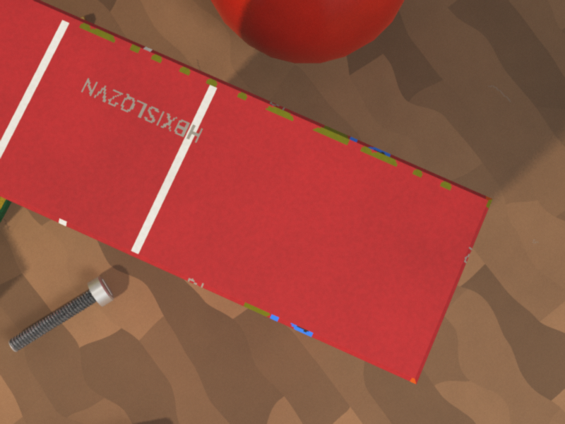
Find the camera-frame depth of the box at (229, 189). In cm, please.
Relative to the camera, the box at (229, 189) sits at a depth of 14 centimeters.
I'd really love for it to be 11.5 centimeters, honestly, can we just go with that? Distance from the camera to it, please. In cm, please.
The camera is separated from the box at (229, 189) by 14 centimeters.
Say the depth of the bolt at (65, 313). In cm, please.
The range from the camera to the bolt at (65, 313) is 29.9 centimeters.
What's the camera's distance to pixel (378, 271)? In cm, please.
The depth of pixel (378, 271) is 13.8 centimeters.
